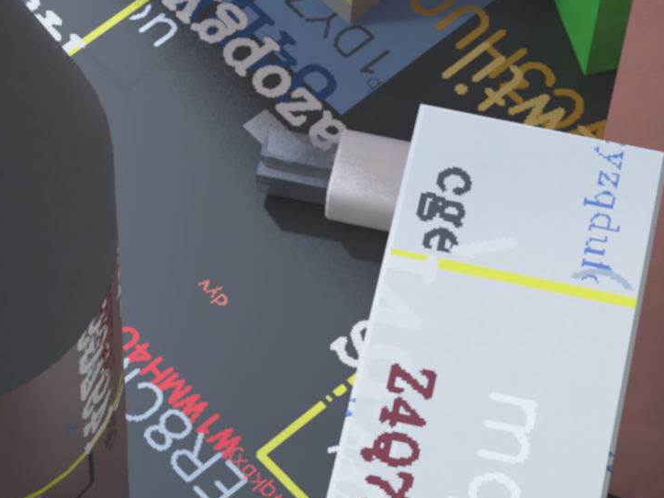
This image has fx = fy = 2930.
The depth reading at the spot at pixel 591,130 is 61.1 centimetres.
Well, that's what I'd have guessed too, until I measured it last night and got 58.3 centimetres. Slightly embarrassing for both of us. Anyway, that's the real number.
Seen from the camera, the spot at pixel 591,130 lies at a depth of 58.3 centimetres.
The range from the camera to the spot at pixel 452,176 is 40.5 centimetres.
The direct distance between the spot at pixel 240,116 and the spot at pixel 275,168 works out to 2.1 centimetres.
